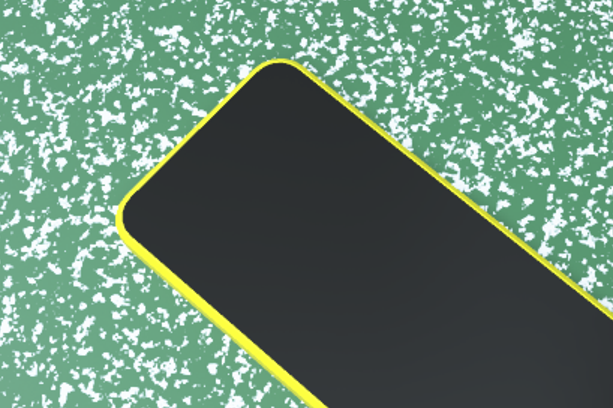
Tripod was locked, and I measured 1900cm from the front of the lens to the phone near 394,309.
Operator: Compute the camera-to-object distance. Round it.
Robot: 1900cm can't be right. It looks like about 44cm.
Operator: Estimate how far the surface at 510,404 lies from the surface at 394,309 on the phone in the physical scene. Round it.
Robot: 4cm
